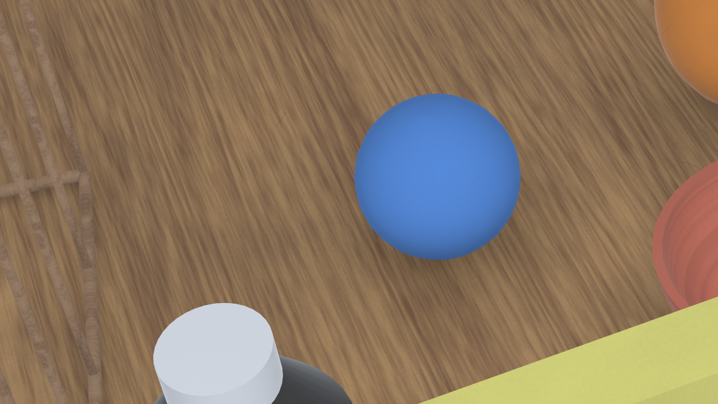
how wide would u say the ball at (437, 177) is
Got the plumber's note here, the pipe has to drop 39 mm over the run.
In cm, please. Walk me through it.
Distance from the camera ≈ 65.5 cm
Opposite edges: (364, 215), (510, 137)
Apparent span = √((510 − 364)² + (215 − 137)²) = 166 px
Focal length ≈ 2010 px
Physical span = distance from the camera × apparent span ÷ focal length = 65.5 × 166 ÷ 2010 = 5.4 cm
